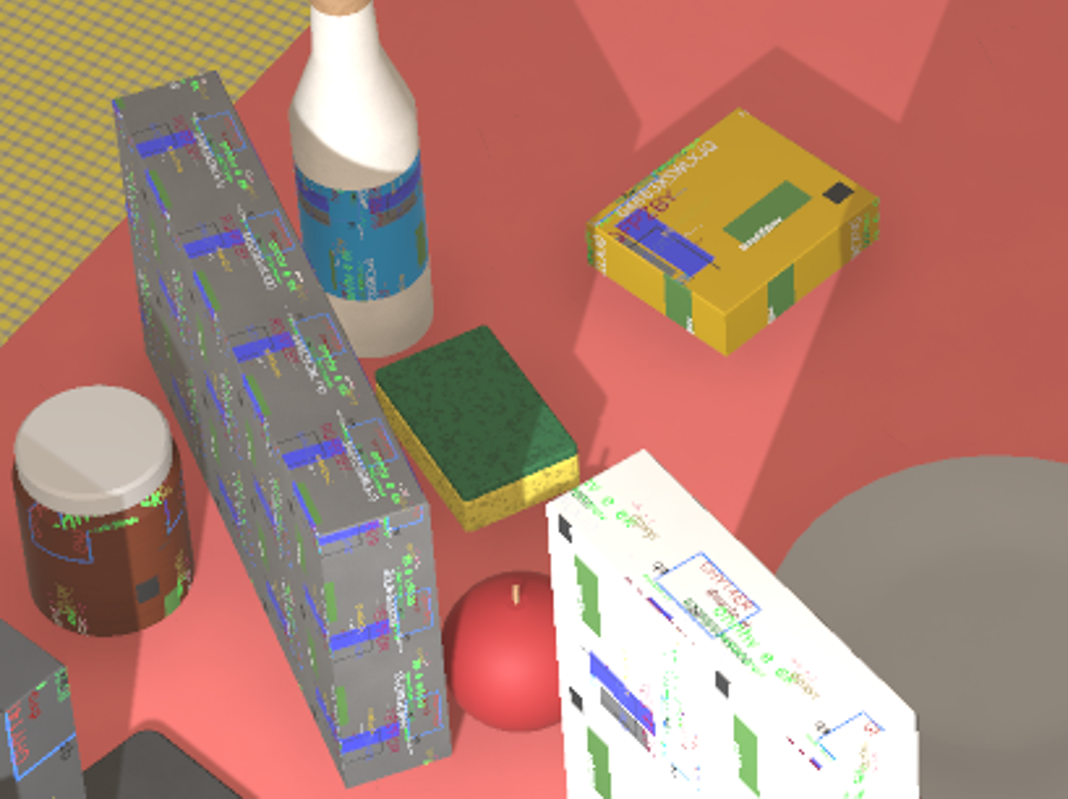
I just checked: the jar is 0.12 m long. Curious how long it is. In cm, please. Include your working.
Physical size = 12.0 cm (from the question)
There's nothing to calculate: the length is 12.0 cm.
